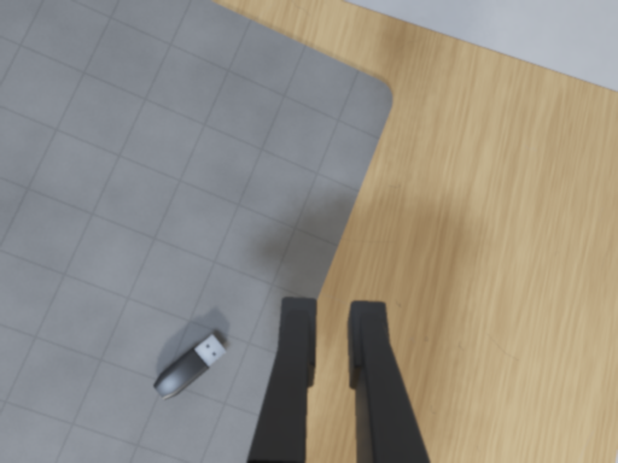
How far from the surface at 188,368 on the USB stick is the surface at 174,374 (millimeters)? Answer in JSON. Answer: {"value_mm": 8}
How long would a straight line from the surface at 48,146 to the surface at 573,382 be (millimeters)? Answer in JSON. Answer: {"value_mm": 334}
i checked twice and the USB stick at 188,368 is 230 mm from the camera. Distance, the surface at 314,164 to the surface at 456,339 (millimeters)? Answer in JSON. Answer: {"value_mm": 133}
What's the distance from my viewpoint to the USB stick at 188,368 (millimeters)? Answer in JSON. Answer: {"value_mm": 230}
